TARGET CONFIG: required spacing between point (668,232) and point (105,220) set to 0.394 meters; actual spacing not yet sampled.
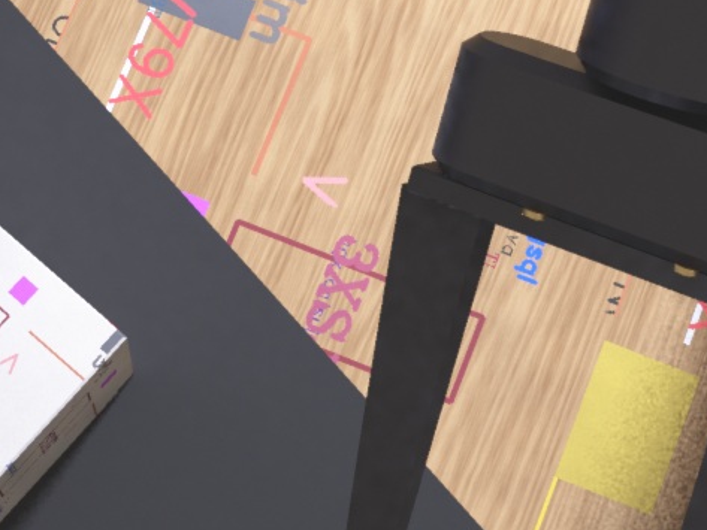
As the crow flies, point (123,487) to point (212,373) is 0.046 meters.
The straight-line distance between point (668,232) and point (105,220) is 0.332 meters.
